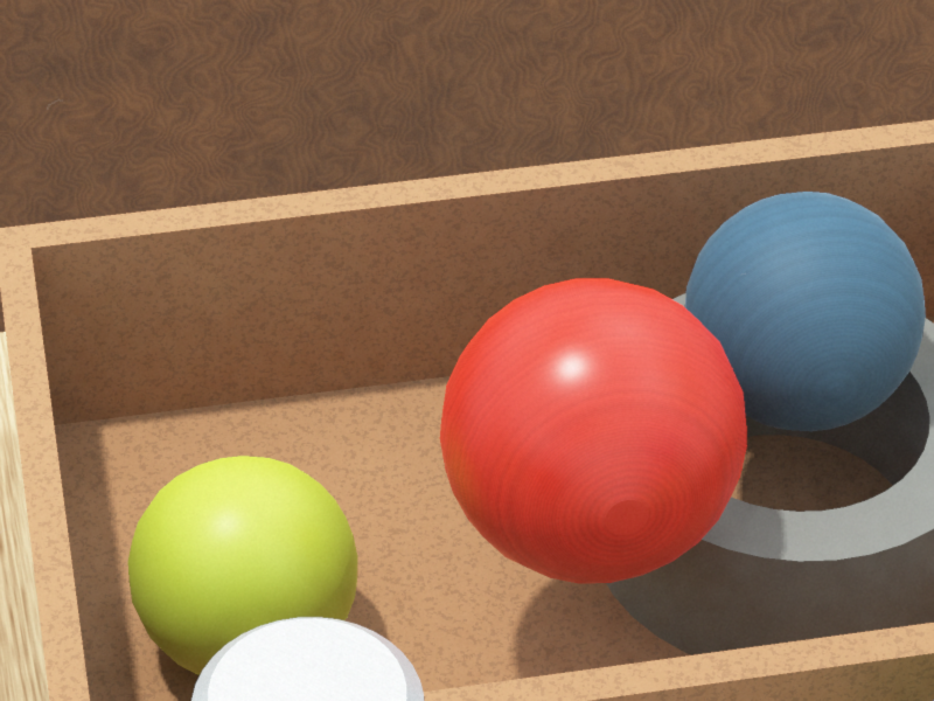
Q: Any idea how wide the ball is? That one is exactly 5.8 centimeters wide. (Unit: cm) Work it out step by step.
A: Physical size = 5.8 cm (from the question)
There's nothing to calculate: the width is 5.8 cm.
